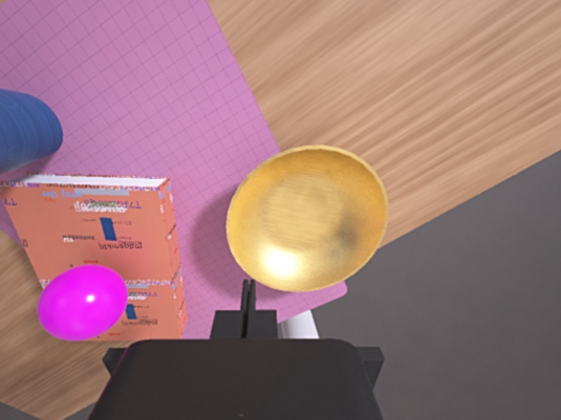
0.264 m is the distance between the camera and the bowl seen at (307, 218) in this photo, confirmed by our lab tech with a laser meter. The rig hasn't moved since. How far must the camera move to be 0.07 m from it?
0.194 m
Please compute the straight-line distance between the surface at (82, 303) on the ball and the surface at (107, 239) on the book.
approx. 0.062 m
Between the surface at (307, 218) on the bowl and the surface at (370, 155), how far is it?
approx. 0.089 m
